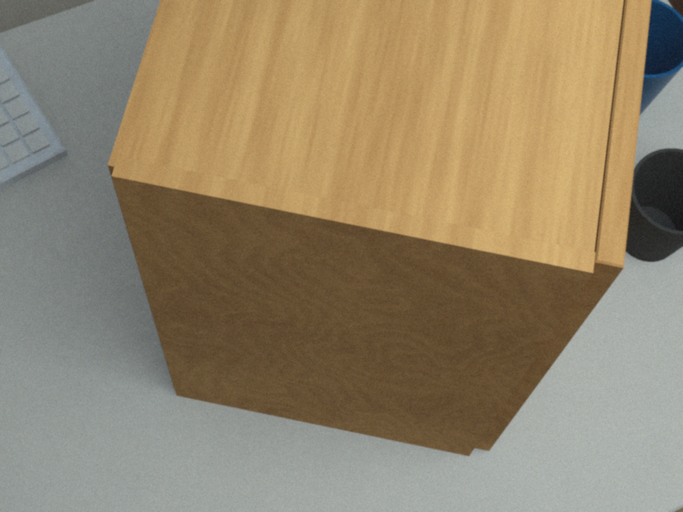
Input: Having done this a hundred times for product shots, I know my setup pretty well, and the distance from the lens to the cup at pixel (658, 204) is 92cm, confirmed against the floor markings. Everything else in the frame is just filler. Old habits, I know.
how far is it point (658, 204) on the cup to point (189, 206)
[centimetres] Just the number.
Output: 51.3
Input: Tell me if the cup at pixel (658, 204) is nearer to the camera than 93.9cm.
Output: yes
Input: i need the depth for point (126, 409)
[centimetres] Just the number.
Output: 83.9
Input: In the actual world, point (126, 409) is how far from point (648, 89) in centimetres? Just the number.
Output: 47.4
